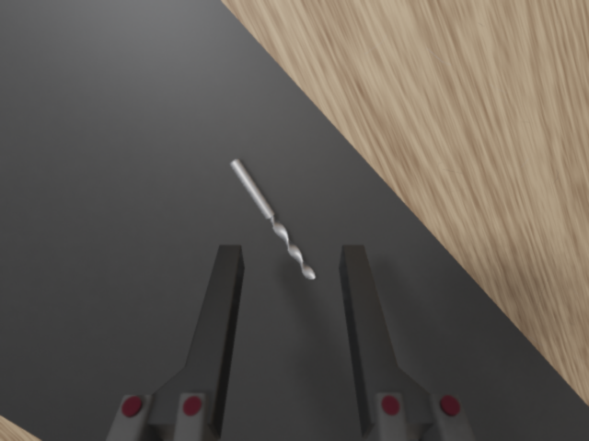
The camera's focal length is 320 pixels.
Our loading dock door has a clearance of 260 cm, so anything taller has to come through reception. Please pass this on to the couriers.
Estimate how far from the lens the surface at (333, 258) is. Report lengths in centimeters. 17.8 cm
